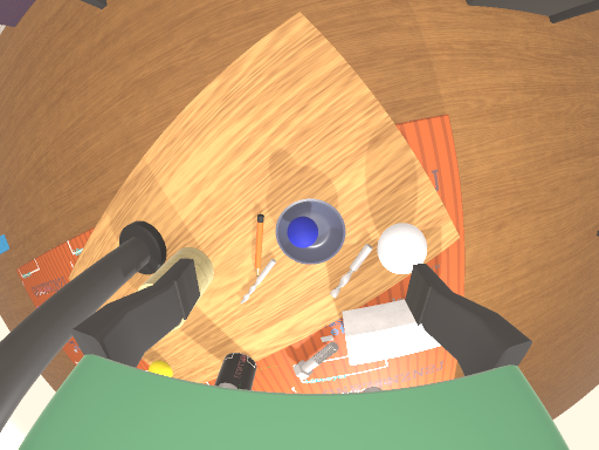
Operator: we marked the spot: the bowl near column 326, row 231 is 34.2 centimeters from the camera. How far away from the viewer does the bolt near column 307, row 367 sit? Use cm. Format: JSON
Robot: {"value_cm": 40.7}
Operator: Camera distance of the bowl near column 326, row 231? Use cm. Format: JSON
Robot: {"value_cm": 34.2}
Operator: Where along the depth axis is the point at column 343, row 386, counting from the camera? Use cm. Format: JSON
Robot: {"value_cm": 45.5}
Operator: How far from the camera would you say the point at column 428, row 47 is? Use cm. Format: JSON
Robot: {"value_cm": 72.6}
